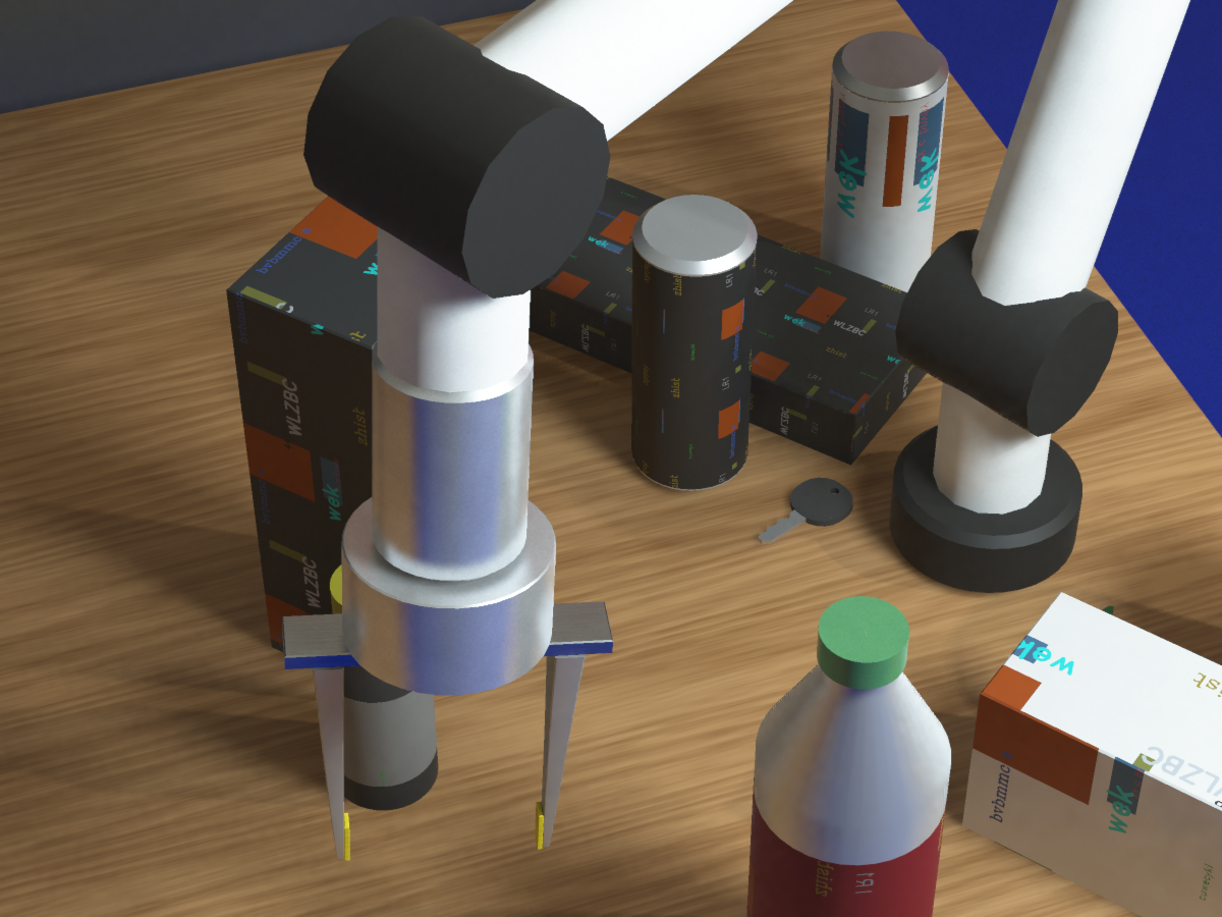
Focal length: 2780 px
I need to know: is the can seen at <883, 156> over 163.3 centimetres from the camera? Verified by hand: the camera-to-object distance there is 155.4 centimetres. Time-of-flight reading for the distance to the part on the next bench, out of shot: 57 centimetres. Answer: no
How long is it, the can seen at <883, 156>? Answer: 14.4 centimetres
